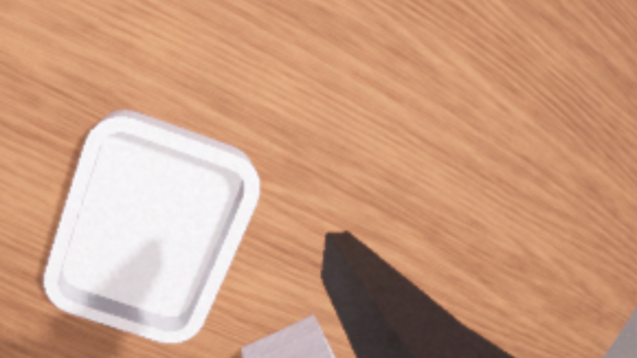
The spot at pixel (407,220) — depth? 11.5 inches.
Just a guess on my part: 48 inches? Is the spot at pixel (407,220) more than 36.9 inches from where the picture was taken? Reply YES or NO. NO.
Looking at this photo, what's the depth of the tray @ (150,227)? 10 inches.
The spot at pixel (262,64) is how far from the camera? 9.7 inches.
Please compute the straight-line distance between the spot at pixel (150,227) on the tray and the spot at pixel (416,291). 6.8 inches.
